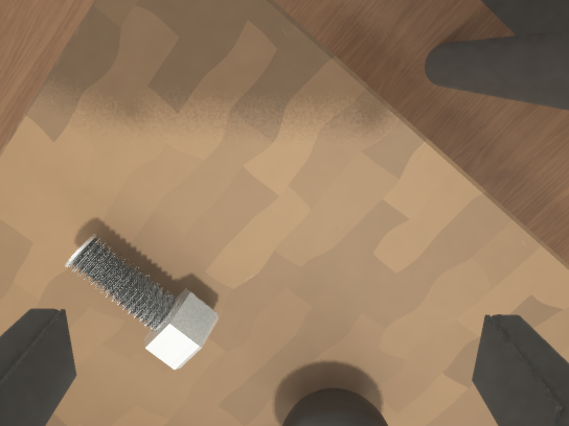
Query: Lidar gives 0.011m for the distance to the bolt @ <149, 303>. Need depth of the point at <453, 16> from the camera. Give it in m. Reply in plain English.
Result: That's 0.871m.
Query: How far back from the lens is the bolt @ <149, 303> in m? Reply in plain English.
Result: That 0.011m doesn't fit this picture. I'd estimate 0.199m.
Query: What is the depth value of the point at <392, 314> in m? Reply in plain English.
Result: About 0.224m from the camera.
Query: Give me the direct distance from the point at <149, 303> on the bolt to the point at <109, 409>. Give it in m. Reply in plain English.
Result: Just about 0.095m.
